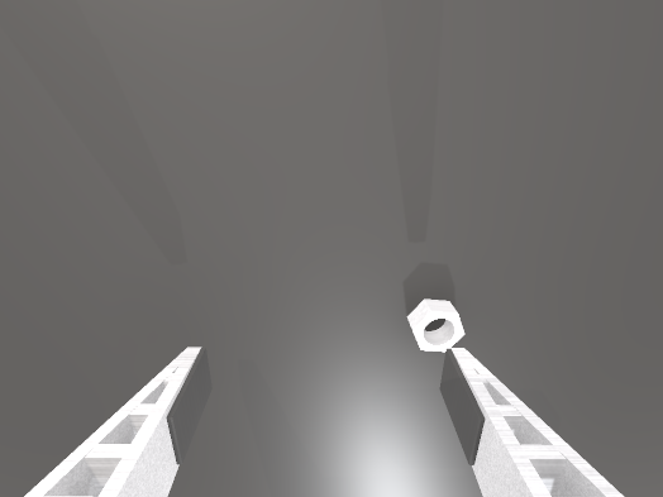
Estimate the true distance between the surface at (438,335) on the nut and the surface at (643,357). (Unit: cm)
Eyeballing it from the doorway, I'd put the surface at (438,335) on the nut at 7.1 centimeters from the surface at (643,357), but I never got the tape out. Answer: My estimate is 8.7 centimeters.
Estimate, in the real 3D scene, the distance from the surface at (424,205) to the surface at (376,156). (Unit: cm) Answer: Estimated: 2.2 centimeters.
